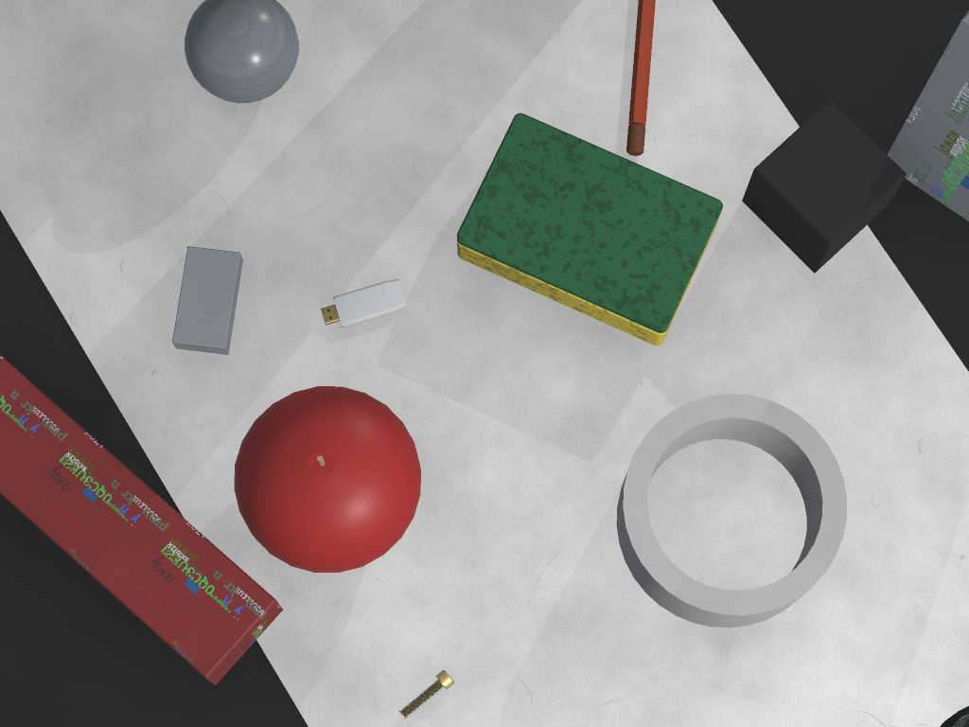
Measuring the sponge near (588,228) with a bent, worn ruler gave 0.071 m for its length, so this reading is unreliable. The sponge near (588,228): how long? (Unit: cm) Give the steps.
Depth ≈ 99.3 cm
Edge pixels: (482, 181), (692, 275)
Apparent span = √((692 - 482)² + (275 - 181)²) = 230 px
Focal length ≈ 2180 px
Real span = depth × apparent span / focal length = 99.3 × 230 / 2180 = 10.5 cm
